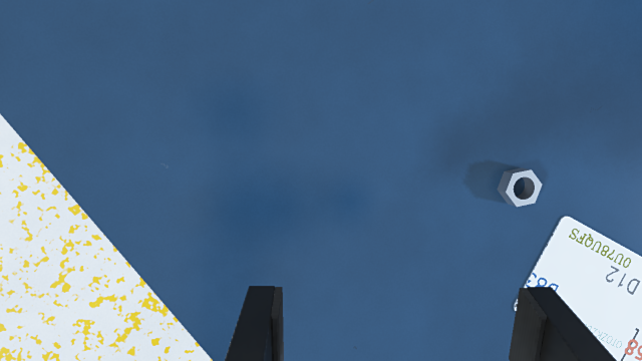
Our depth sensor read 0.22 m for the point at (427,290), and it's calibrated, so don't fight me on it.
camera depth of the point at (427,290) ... 0.22 m
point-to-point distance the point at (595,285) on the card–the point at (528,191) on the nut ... 0.058 m
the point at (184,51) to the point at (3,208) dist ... 0.088 m
